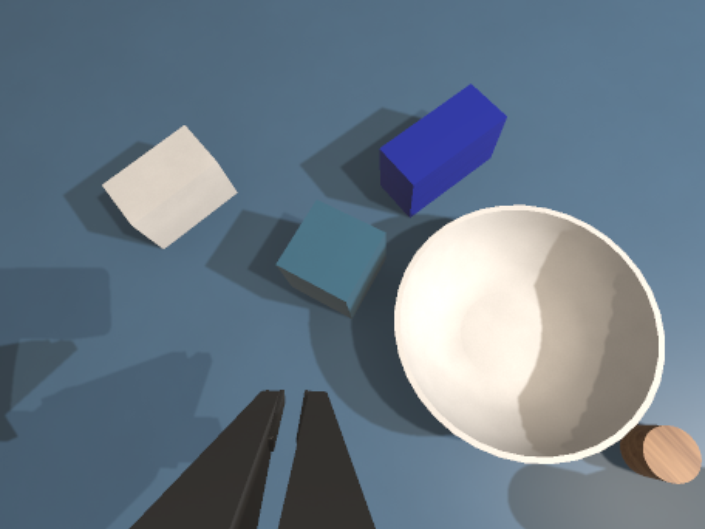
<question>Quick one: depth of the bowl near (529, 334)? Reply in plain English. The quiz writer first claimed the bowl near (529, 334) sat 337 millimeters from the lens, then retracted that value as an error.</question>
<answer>Looks like 265 millimeters.</answer>
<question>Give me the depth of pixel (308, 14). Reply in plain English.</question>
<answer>It's roughly 364 millimeters from the lens.</answer>
